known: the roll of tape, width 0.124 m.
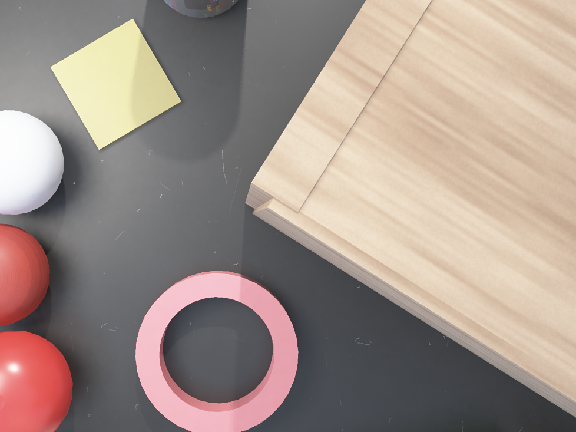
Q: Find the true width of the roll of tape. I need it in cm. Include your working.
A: True size = 12.4 cm, as given
There's nothing to calculate: the width is 12.4 cm.
